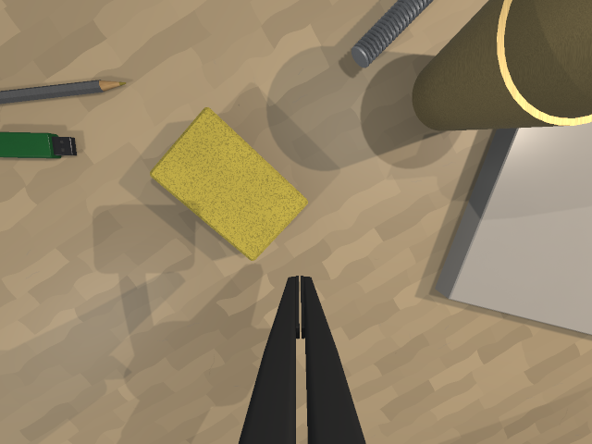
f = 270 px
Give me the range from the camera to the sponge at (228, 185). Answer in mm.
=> Its depth is about 168 millimetres.
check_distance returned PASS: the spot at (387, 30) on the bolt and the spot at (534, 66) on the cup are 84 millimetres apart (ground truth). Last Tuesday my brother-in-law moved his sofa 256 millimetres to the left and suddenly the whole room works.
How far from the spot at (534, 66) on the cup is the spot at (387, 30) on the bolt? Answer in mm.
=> The stated value is 84 millimetres.
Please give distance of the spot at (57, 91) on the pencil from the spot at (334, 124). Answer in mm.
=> I get 176 millimetres.
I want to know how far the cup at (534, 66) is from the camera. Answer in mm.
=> Depth: 150 millimetres.
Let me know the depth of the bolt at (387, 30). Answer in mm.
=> It's 159 millimetres away.
